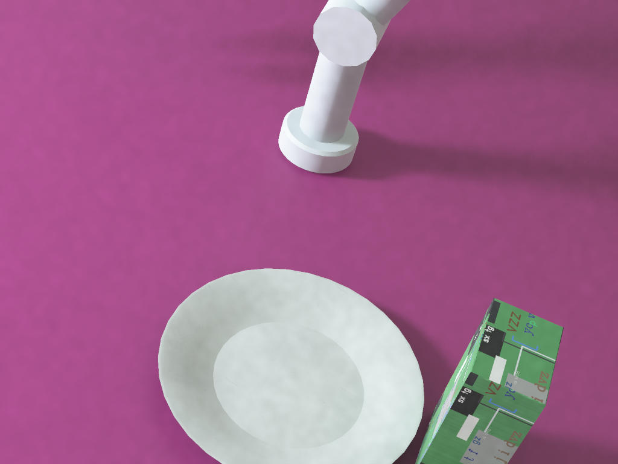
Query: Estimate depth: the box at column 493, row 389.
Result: 811 mm
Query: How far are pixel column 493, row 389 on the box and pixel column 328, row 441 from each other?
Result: 195 mm
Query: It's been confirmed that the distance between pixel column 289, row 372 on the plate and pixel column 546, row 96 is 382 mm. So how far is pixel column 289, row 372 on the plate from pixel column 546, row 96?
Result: 382 mm
